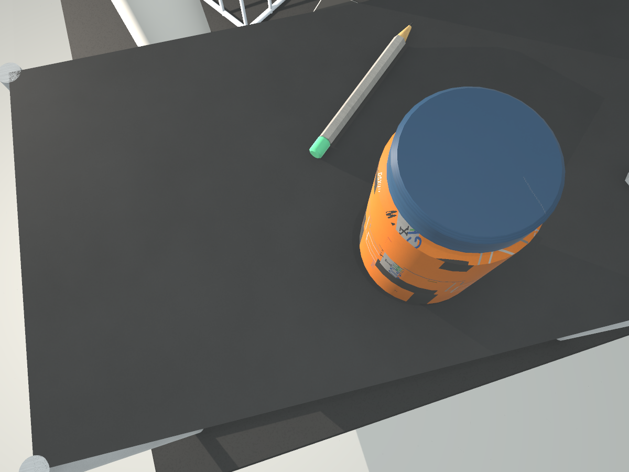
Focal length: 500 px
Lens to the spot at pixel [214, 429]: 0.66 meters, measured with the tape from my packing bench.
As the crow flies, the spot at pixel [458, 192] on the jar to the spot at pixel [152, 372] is 0.207 meters.
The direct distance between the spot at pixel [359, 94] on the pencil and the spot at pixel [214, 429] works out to 0.505 meters.
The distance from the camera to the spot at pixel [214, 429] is 0.66 meters.
